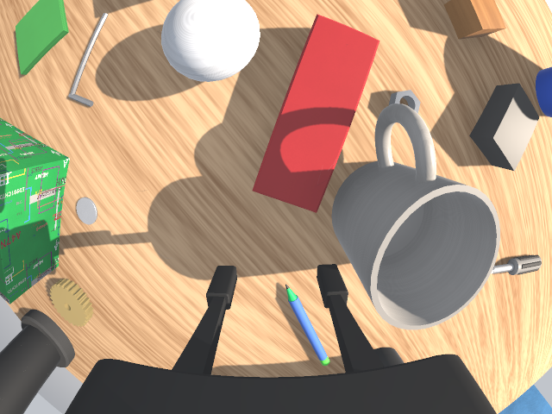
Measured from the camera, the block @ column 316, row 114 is 5.6 inches away.
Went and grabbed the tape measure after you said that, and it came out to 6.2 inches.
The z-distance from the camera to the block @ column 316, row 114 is 6.2 inches.
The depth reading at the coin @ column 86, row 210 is 7.9 inches.
